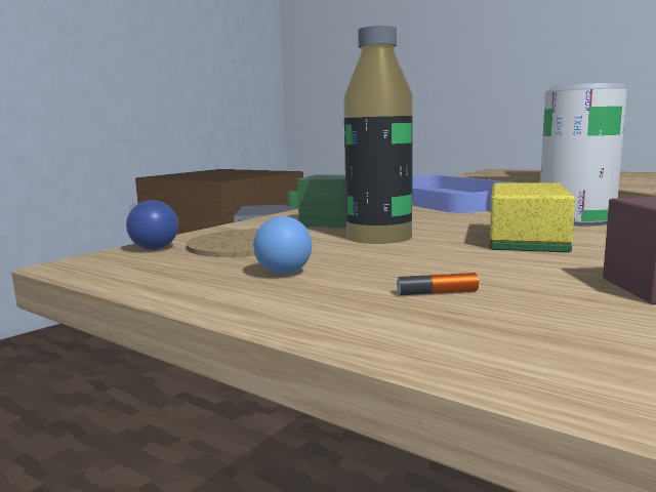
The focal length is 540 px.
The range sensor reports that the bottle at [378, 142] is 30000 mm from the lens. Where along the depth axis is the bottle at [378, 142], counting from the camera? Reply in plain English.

30000 mm can't be right. It looks like about 415 mm.

